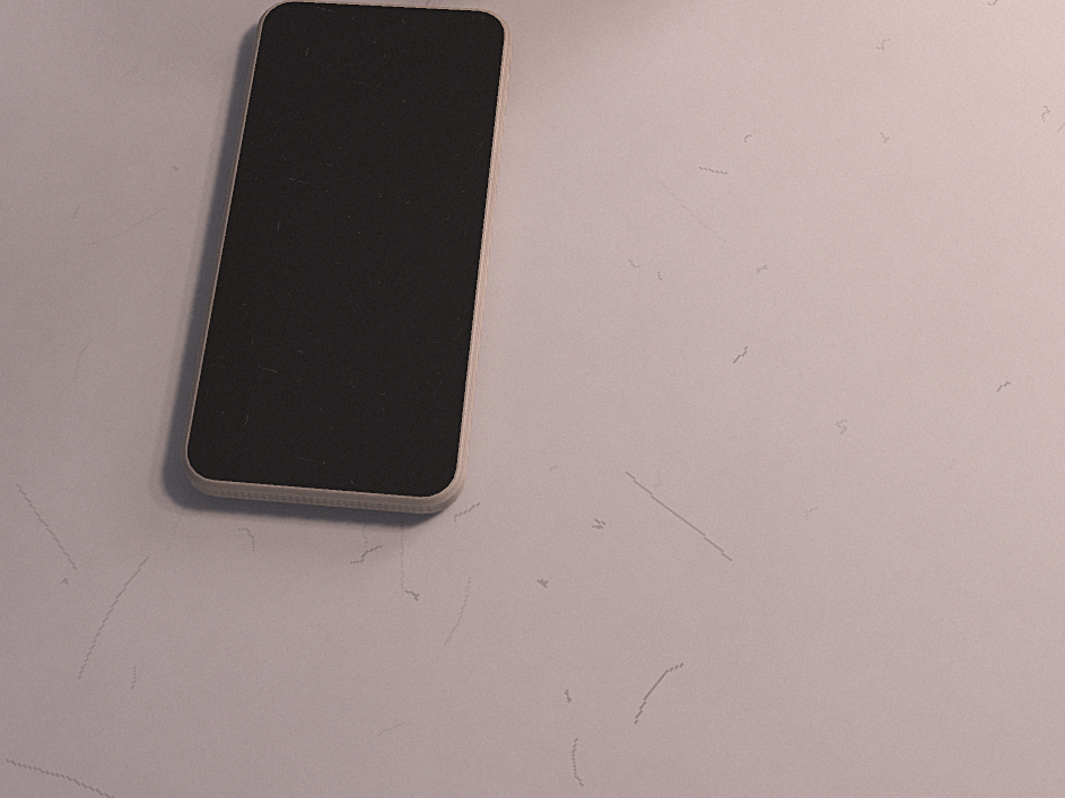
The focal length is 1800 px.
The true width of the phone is 71 millimetres.
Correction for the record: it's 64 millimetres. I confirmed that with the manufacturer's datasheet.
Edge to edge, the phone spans 64 millimetres.
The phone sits 421 millimetres from the camera.
